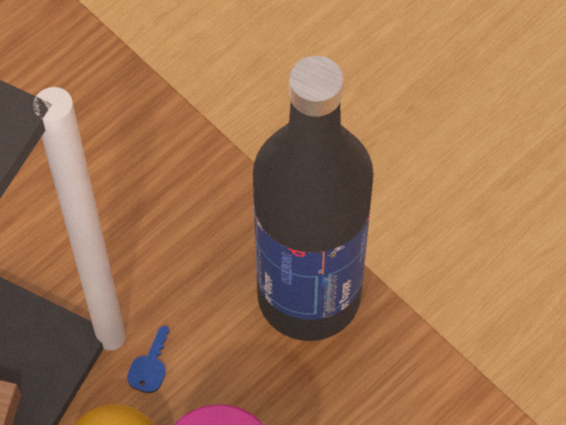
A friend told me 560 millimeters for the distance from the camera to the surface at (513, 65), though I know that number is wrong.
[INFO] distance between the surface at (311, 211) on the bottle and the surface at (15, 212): 311 millimeters.
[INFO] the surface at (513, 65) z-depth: 2190 millimeters.
